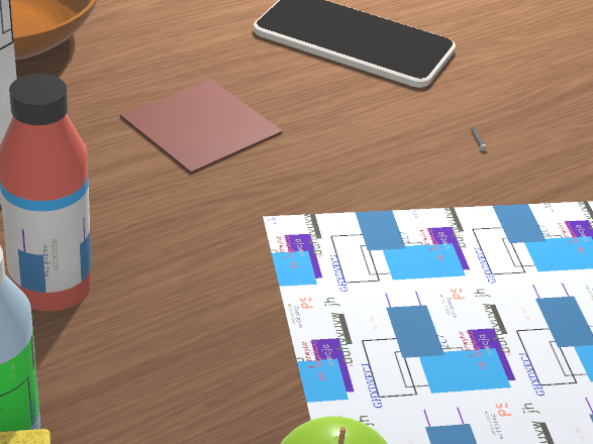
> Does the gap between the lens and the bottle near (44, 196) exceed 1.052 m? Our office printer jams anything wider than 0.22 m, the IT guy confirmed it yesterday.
No.
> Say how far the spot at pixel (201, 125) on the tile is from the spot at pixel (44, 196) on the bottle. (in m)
Roughly 0.226 m.
